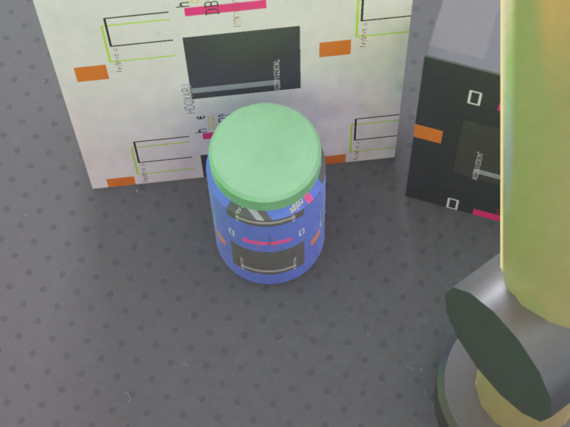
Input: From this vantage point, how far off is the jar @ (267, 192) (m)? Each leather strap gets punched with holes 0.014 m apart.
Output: 0.786 m.
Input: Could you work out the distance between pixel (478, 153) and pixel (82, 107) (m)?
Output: Looks like 0.237 m.
